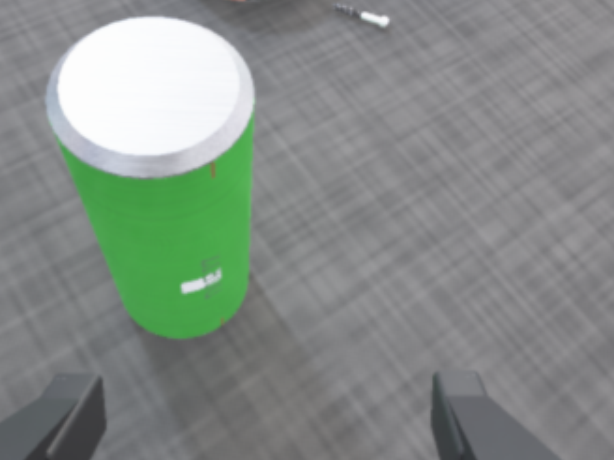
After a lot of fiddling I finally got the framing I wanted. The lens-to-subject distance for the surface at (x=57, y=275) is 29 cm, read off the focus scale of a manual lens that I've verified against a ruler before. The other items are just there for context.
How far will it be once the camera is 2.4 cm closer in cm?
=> 26.6 cm
